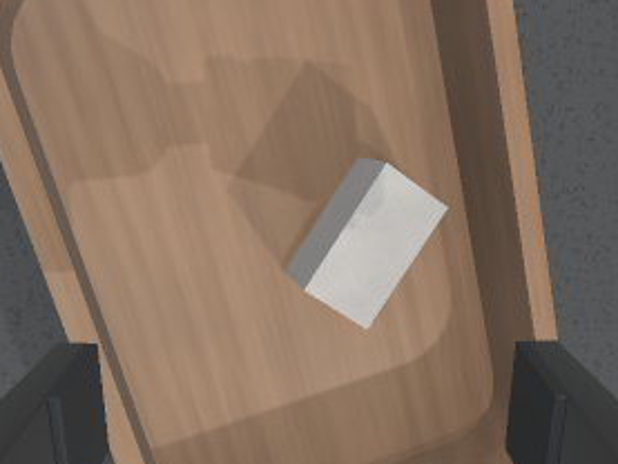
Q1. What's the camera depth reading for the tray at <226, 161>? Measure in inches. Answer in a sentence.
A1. Measured from the camera, the tray at <226, 161> is 9.3 inches away.

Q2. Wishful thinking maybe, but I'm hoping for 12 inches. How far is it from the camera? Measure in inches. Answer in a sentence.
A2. The camera sees the tray at <226, 161> at a depth of 9.3 inches.

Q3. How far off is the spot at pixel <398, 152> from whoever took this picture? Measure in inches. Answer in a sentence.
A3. Measured from the camera, the spot at pixel <398, 152> is 9.9 inches away.

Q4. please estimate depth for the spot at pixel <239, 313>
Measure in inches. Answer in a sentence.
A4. The distance from the camera to the spot at pixel <239, 313> is 9.7 inches.

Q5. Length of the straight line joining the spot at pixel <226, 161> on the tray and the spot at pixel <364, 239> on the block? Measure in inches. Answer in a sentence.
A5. Going straight from the spot at pixel <226, 161> on the tray to the spot at pixel <364, 239> on the block covers 2 inches.

